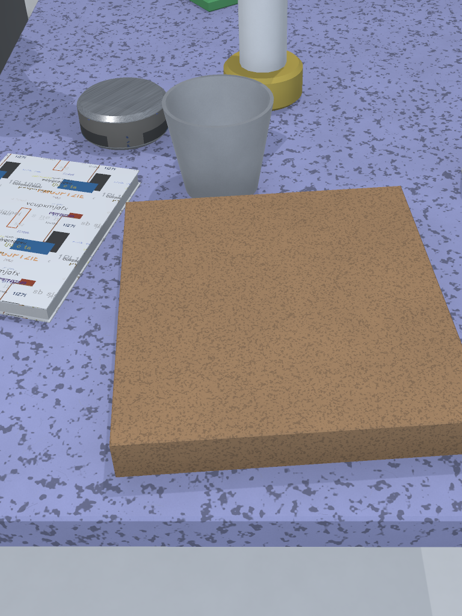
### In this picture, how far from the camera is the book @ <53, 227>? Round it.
around 65cm

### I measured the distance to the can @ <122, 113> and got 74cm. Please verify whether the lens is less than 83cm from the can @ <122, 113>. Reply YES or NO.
YES

